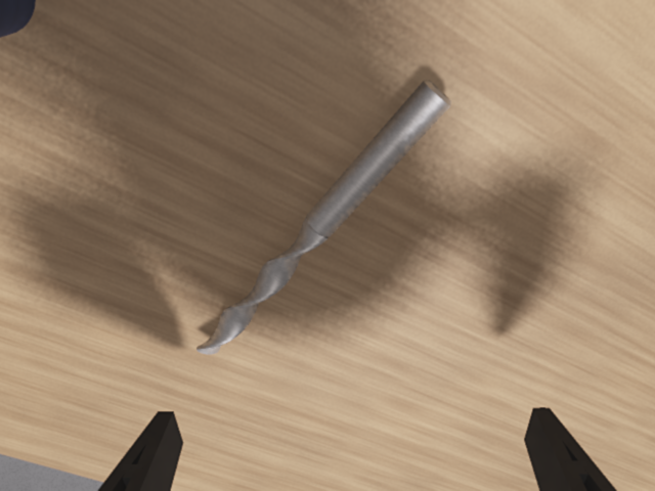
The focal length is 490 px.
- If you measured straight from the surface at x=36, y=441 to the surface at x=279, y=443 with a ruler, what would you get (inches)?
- Roughly 3.5 inches
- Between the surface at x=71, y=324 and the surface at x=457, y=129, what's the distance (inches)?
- Roughly 5 inches
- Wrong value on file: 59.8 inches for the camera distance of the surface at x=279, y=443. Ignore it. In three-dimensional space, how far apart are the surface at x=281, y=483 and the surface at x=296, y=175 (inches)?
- Roughly 5.4 inches
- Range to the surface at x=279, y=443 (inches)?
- Roughly 7.3 inches
